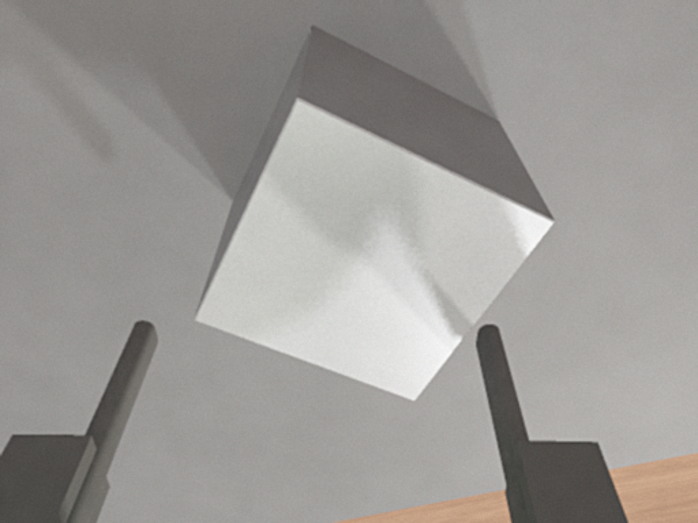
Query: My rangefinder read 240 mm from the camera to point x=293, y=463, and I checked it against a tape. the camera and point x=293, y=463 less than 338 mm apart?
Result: yes
